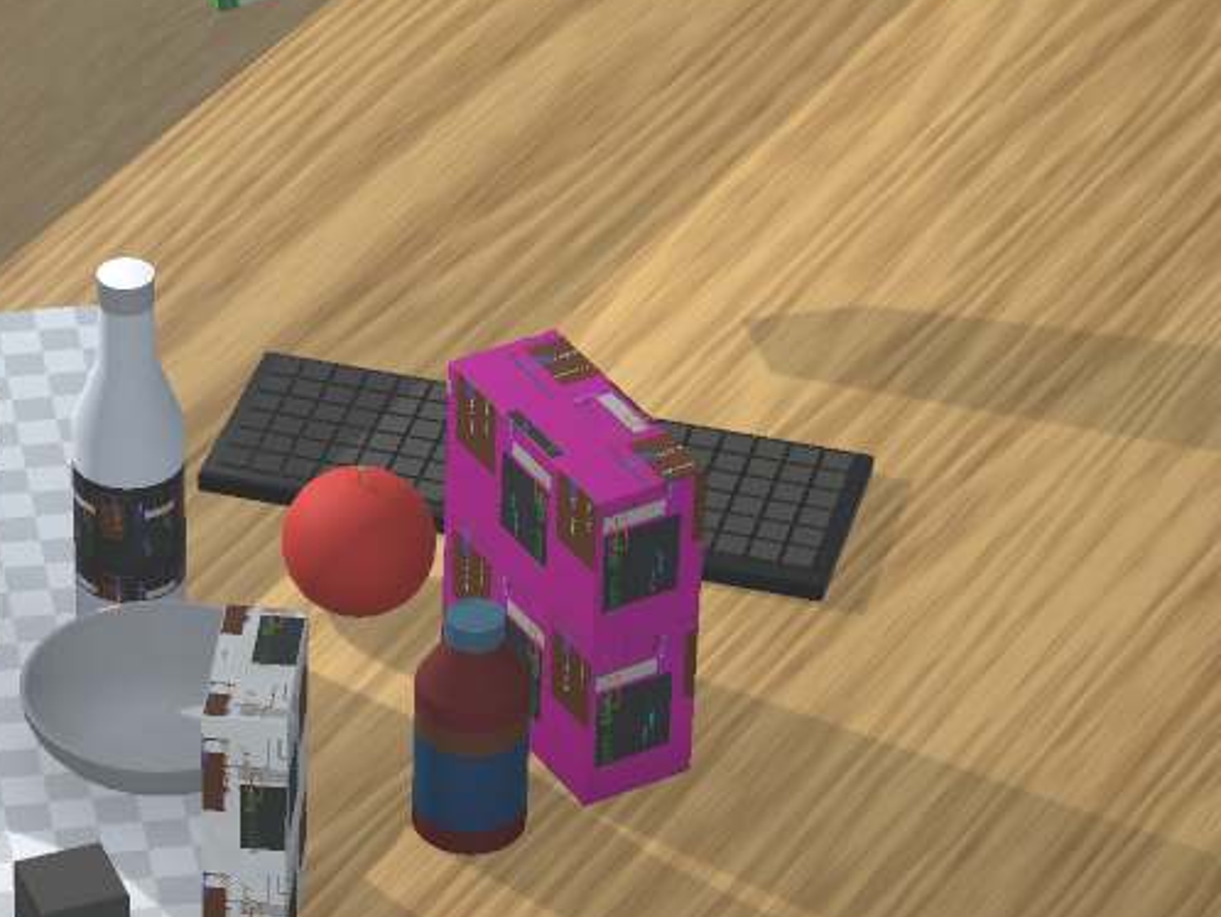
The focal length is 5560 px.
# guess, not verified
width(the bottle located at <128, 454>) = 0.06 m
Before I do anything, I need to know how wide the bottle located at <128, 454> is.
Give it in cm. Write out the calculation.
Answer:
Distance ≈ 293.2 cm
Edge pixels: (71, 438), (182, 435)
Apparent size = sqrt((182 - 71)^2 + (438 - 435)^2) = 111 px
Real size = distance * apparent size / focal length = 293.2 * 111 / 5560 = 5.9 cm
